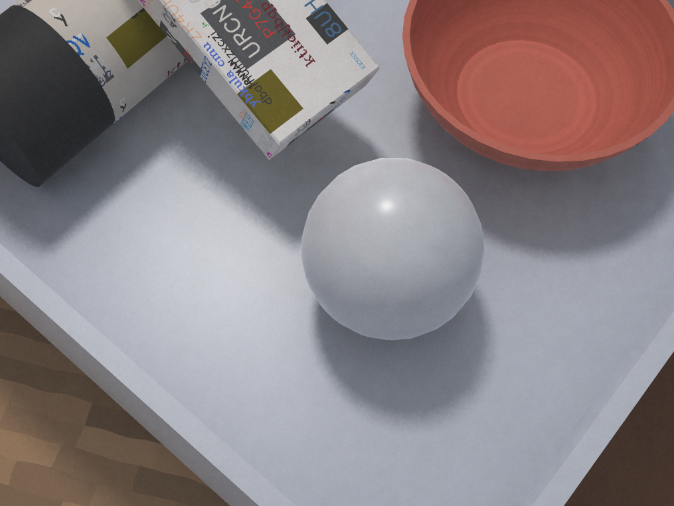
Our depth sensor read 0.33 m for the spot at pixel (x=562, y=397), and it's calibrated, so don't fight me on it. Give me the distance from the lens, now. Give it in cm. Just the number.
33

